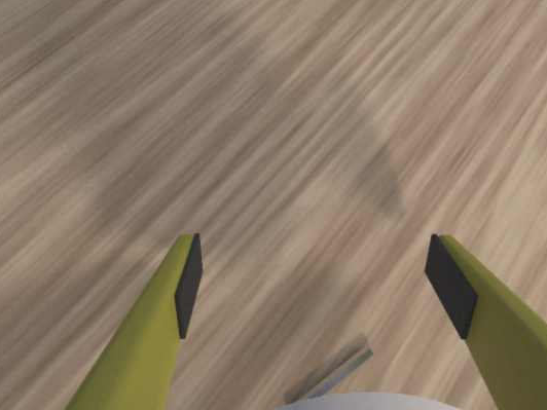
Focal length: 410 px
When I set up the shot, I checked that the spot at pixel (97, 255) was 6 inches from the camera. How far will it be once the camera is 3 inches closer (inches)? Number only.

3

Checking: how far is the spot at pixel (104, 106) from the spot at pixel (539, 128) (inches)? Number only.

8

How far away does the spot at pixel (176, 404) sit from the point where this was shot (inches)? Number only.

6

